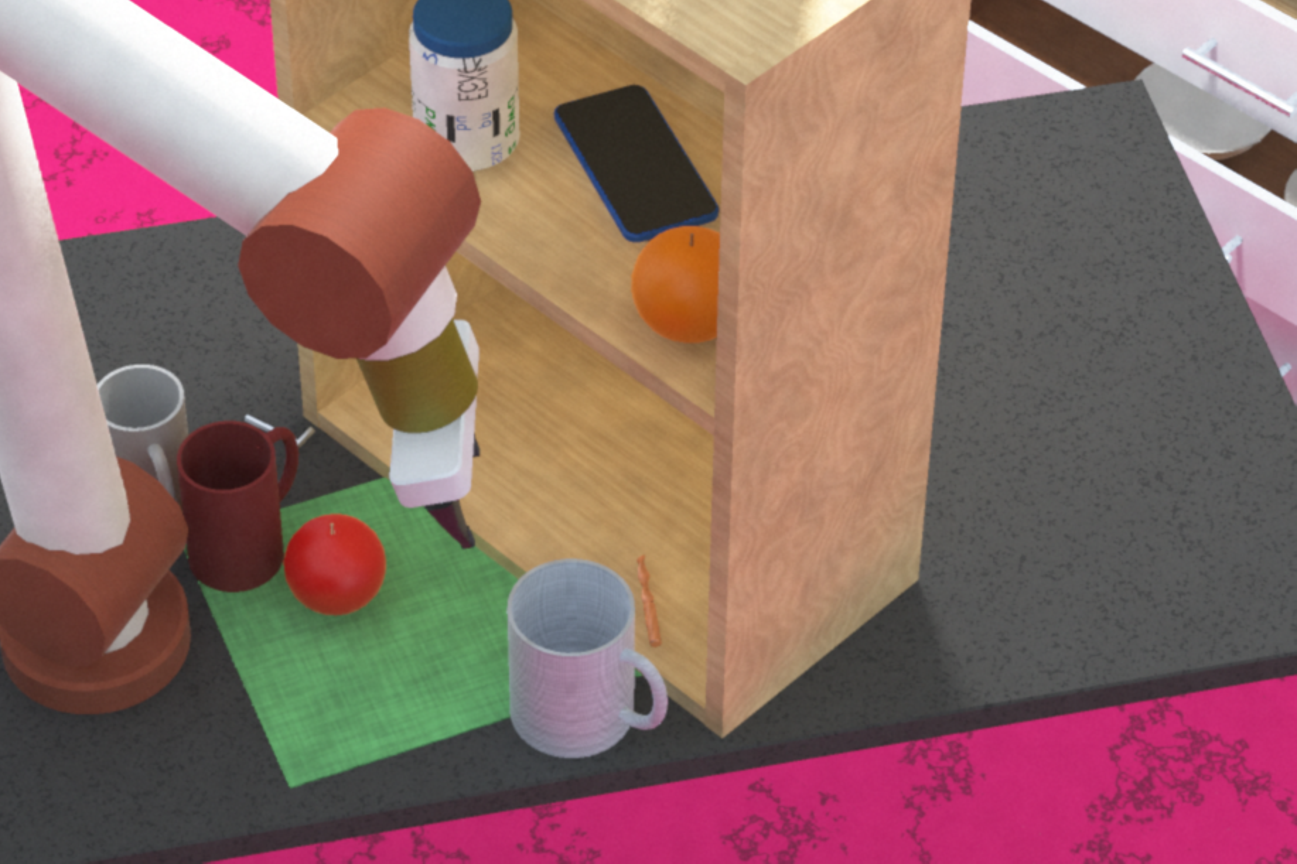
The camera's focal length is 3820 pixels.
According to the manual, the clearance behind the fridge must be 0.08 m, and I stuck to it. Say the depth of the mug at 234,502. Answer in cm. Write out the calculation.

Real size ≈ 12.9 cm
Edge pixels: (237, 422), (237, 591)
Size in pixels = 591 - 422 = 169 px
Depth = focal length · real size / size in pixels = 3820 · 12.9 / 169 = 291.6 cm
